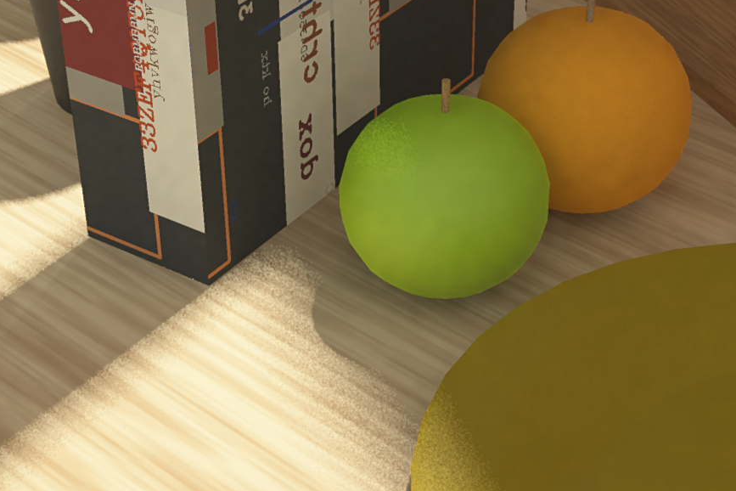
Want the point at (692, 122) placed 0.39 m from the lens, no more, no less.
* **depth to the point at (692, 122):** 0.59 m.
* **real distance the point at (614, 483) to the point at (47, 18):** 0.27 m.
